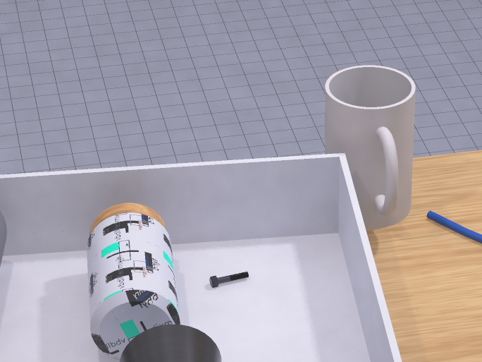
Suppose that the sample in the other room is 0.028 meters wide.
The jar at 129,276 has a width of 0.06 meters.
